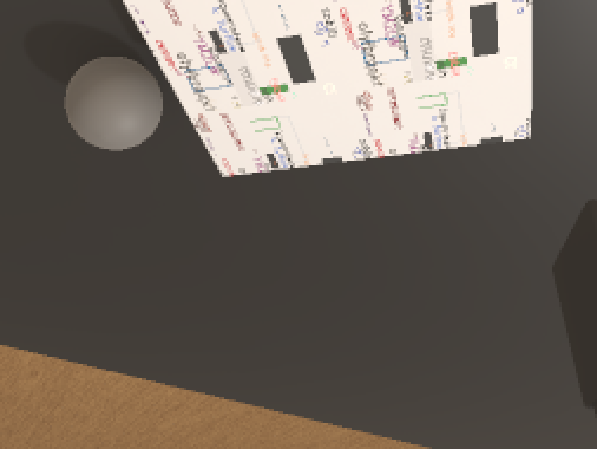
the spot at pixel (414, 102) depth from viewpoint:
21.5 cm
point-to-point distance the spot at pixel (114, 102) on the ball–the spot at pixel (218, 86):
6.6 cm
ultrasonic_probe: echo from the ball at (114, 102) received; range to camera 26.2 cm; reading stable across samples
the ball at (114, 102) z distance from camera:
26.2 cm
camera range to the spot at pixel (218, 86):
21.5 cm
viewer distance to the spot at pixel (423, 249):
39.9 cm
